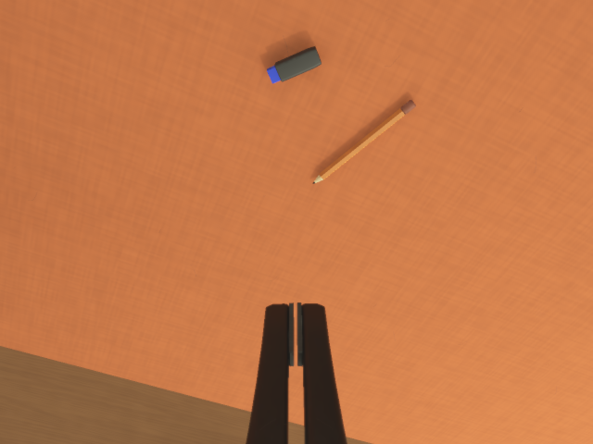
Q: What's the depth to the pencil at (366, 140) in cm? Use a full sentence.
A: Measured from the camera, the pencil at (366, 140) is 37.9 cm away.
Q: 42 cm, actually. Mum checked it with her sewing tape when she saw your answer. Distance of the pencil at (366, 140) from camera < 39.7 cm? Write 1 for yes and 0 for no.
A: 0
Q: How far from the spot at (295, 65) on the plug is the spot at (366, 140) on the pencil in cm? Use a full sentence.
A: Measured point to point, the spot at (366, 140) on the pencil and the spot at (295, 65) on the plug are 9.8 cm apart.
